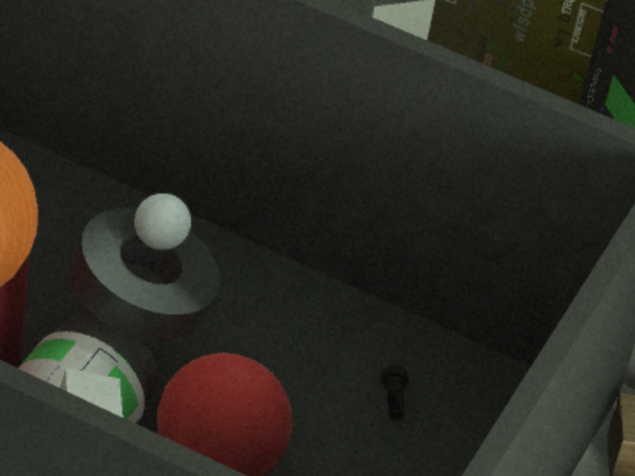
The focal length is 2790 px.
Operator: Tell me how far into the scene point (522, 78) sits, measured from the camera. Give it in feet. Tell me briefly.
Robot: Point (522, 78) is at a depth of 5 feet.
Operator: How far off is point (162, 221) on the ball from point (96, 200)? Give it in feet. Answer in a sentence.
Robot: The direct distance between point (162, 221) on the ball and point (96, 200) works out to 0.5 feet.
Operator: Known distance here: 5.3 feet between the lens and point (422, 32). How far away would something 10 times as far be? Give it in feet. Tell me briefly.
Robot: That would be 53 feet.
